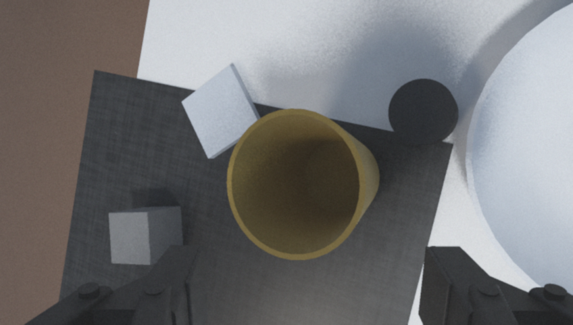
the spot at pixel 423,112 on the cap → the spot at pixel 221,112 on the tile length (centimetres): 15.3
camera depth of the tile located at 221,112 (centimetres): 33.1
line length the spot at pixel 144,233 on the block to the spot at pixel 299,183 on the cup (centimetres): 12.4
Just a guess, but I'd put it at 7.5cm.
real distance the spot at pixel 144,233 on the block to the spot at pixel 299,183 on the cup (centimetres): 12.4
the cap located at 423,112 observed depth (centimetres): 25.1
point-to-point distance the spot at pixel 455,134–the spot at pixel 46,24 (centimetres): 187.1
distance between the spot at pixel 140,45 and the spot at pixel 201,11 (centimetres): 128.7
